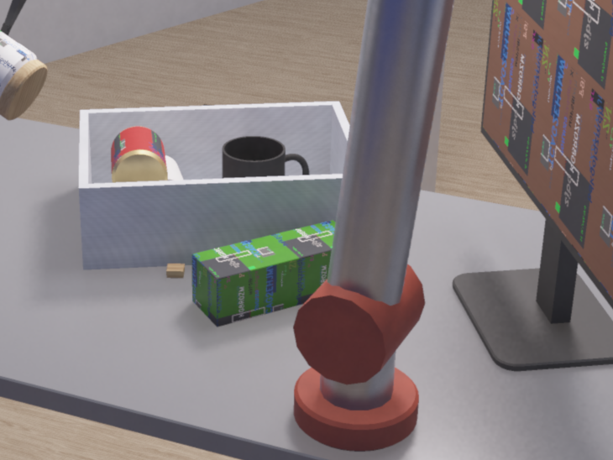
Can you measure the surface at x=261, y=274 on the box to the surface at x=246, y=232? 0.14 m
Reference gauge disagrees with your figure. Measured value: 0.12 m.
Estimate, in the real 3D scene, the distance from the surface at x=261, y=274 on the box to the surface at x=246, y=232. 0.12 m
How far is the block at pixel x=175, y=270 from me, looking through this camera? 1.53 m
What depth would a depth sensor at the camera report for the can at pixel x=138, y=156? 1.53 m
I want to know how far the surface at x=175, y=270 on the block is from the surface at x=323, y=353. 0.35 m
